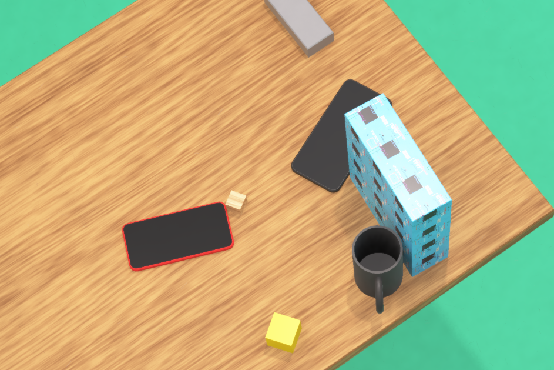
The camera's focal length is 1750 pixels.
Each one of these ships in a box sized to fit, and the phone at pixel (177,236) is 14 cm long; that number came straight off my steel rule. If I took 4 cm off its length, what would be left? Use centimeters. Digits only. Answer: 10
